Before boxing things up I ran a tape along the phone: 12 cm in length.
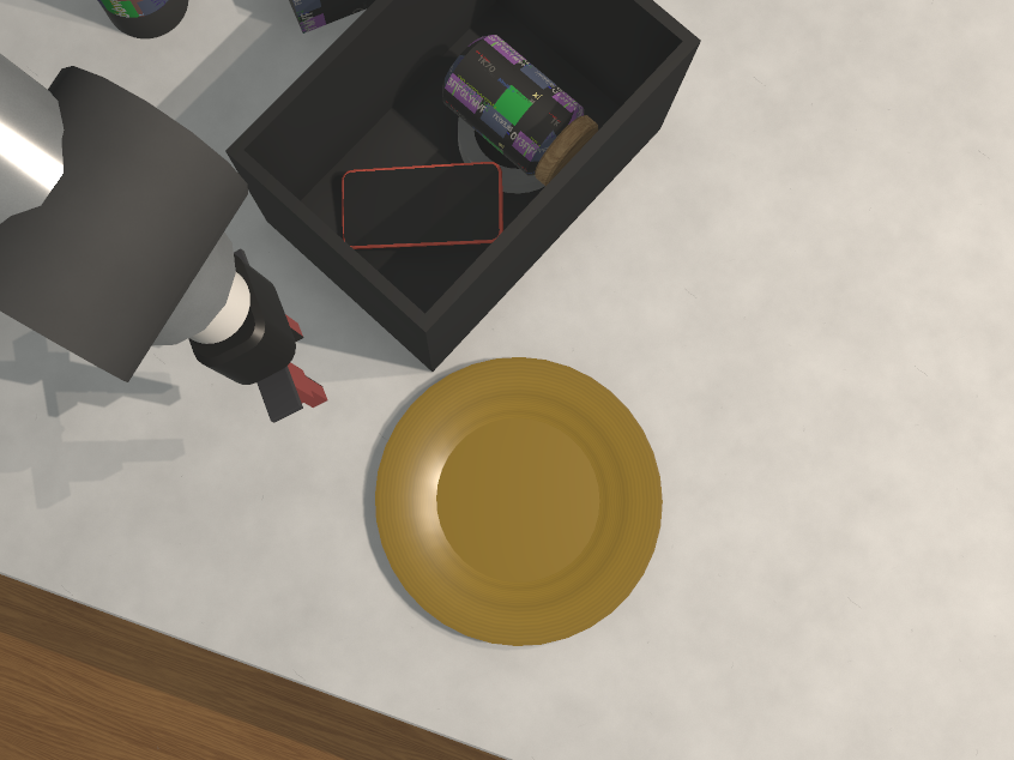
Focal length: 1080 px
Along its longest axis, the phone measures 12 cm.
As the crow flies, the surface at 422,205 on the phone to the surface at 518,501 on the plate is 22.7 cm.
